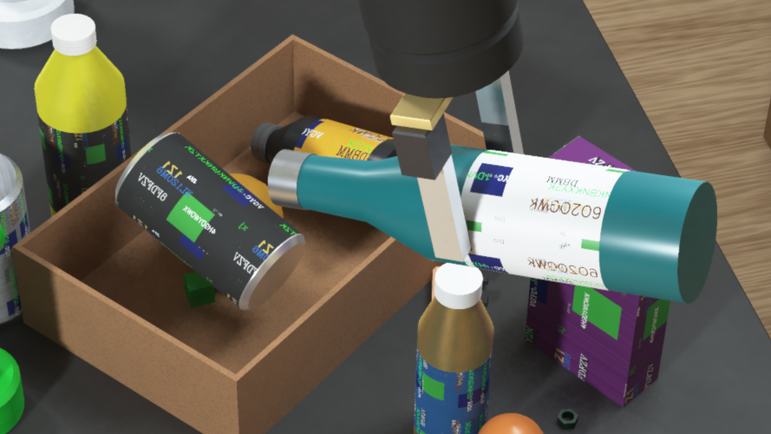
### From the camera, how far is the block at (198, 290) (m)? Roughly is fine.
1.5

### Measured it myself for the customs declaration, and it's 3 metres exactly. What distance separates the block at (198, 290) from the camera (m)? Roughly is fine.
3

